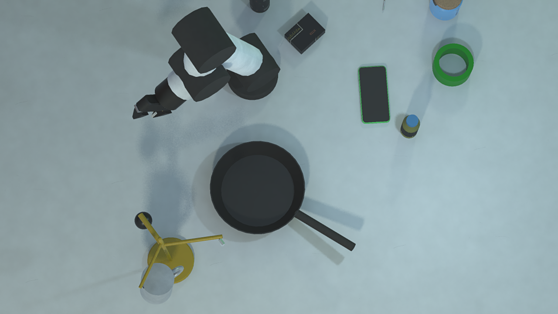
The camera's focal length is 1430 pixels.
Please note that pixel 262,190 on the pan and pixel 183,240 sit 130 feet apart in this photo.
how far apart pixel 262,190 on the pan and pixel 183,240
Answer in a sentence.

That 130 feet doesn't fit this picture. I'd estimate 1.2 feet.

